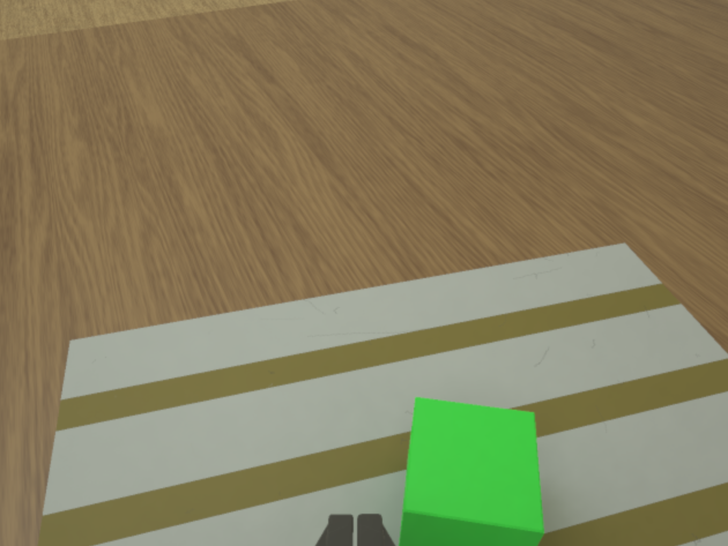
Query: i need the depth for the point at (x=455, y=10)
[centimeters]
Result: 59.8
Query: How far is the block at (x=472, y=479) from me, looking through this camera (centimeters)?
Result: 17
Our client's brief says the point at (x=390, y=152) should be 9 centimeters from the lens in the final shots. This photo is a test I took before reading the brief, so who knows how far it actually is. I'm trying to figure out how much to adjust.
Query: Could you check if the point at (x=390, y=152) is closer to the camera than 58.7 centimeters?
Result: Yes.
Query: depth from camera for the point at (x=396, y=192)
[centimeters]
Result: 35.2
